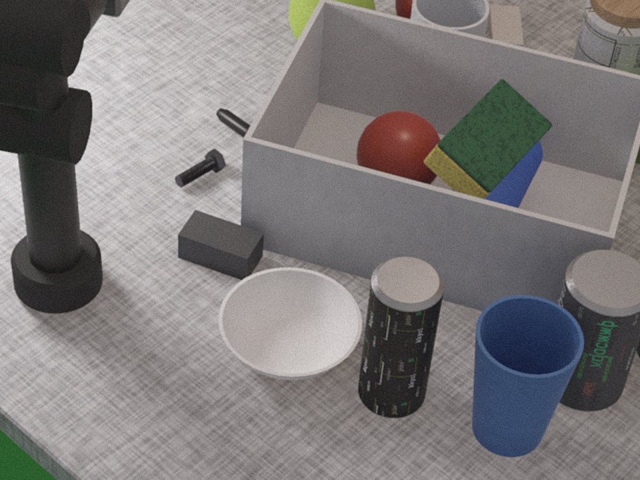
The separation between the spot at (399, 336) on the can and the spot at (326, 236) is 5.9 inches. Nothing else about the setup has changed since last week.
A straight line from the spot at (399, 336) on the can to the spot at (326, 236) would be 5.9 inches long.
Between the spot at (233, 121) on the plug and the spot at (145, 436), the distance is 11.6 inches.
